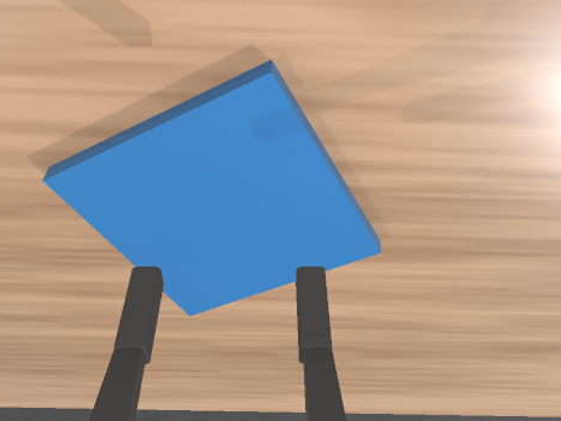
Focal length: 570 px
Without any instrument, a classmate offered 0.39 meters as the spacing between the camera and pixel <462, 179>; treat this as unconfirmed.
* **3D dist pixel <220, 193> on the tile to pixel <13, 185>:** 0.069 meters.
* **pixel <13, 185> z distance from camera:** 0.186 meters.
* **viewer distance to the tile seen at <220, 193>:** 0.18 meters.
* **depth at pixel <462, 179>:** 0.185 meters.
